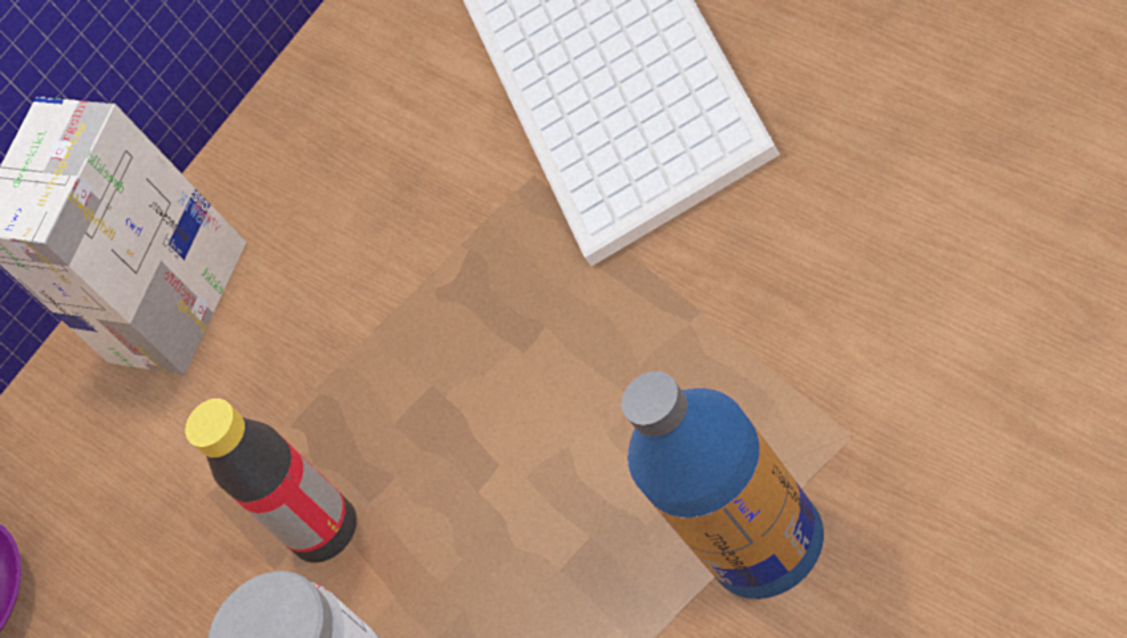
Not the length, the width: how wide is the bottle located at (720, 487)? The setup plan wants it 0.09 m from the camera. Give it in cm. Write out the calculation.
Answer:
Distance from the camera ≈ 136.0 cm
Edge pixels: (666, 520), (766, 443)
Span in pixels = √((766 - 666)² + (520 - 443)²) = 126 px
Focal length ≈ 2670 px
Actual span = distance from the camera · span in pixels / focal length = 136.0 · 126 / 2670 = 6.4 cm
